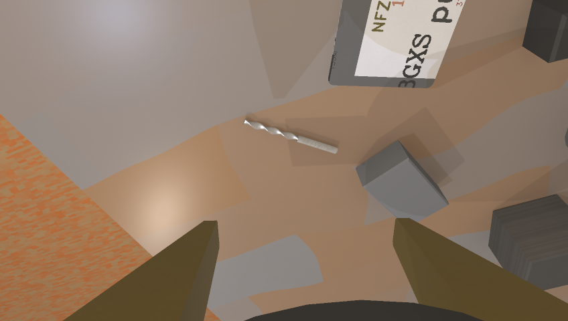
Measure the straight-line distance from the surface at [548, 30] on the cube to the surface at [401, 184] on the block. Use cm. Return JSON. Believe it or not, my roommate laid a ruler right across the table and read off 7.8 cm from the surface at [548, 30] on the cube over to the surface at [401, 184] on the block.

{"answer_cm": 7.8}

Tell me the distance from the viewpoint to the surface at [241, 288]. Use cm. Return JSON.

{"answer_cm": 23.1}

